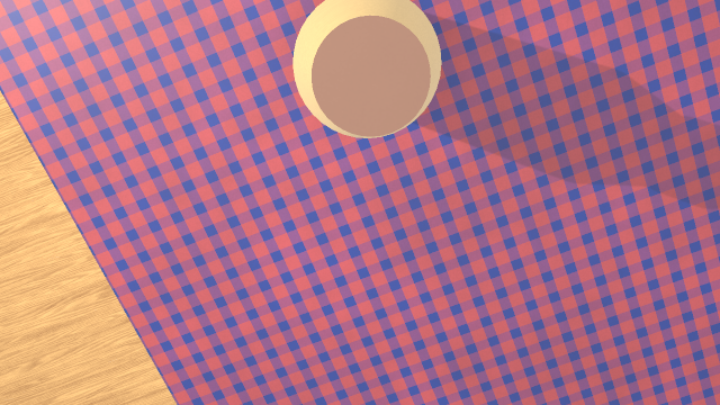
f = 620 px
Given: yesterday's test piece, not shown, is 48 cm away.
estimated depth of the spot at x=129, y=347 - 104 cm
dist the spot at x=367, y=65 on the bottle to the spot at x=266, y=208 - 16.7 cm
